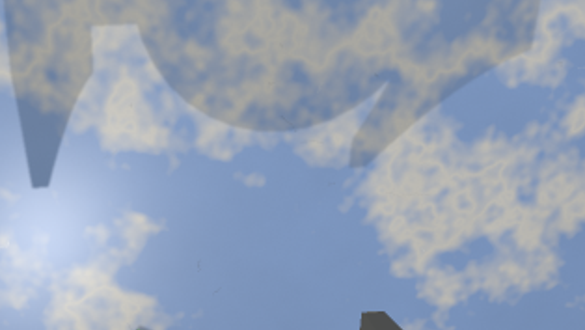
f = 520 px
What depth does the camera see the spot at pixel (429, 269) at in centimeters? Approx. 22 centimetres.
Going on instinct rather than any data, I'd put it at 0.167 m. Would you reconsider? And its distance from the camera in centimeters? Approx. 22 centimetres.
